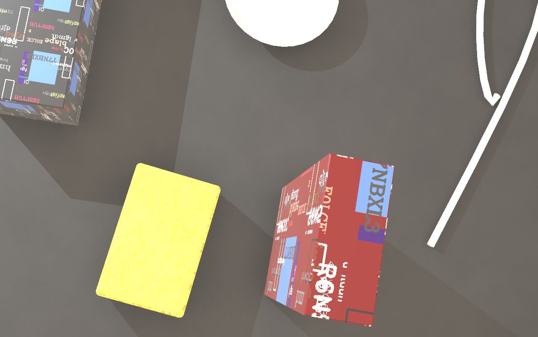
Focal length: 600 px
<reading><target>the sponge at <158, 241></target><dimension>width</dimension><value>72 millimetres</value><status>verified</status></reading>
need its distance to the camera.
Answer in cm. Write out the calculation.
Actual size = 7.2 cm, as given
Endpoints: (116, 228), (201, 253)
Size in the image = sqrt((201 - 116)^2 + (253 - 228)^2) = 89 px
Distance = focal length * actual size / size in the image = 600 * 7.2 / 89 = 48.5 cm
